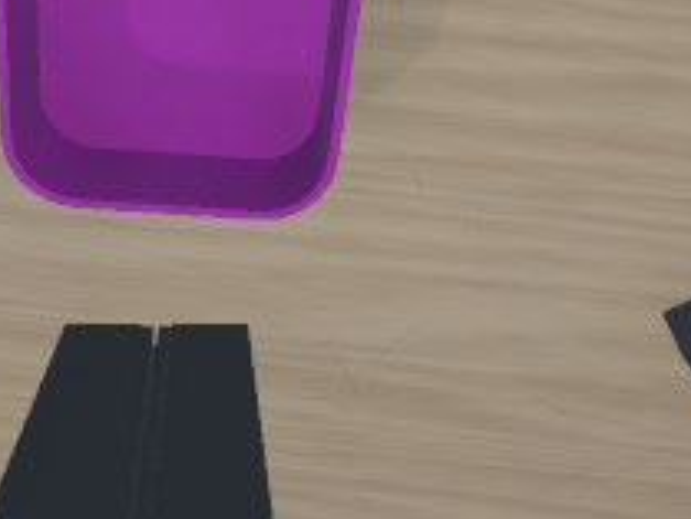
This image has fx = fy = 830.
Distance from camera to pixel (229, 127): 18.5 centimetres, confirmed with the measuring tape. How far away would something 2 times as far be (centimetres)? 37 centimetres
